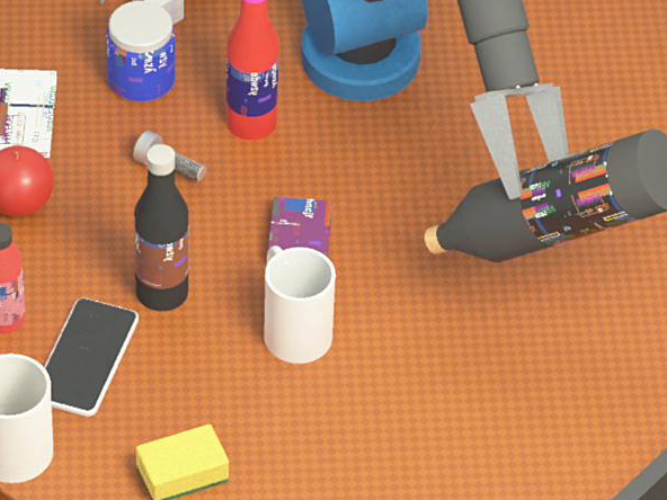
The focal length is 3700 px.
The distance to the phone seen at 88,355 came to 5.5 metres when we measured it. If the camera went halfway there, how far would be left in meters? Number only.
2.75
